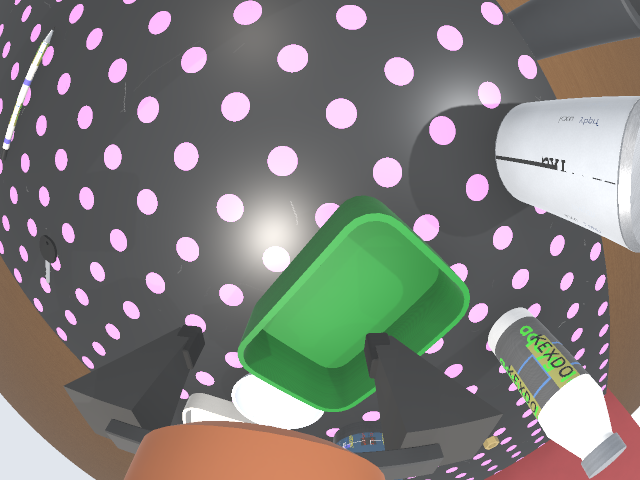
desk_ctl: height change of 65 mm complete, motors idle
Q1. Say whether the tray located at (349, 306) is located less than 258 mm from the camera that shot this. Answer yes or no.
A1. Yes.

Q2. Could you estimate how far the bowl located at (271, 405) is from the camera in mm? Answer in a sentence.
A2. Its depth is about 237 mm.

